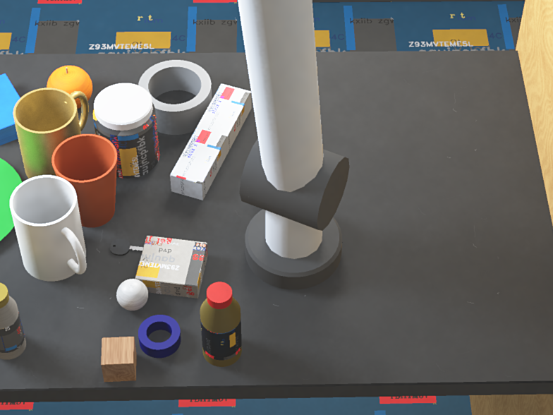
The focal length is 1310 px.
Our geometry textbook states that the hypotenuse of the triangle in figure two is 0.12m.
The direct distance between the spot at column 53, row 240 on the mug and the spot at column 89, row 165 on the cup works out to 0.15m.
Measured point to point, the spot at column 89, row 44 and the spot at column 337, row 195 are 1.61m apart.
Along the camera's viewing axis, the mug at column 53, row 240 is 1.63m out.
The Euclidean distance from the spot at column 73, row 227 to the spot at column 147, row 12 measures 1.61m.
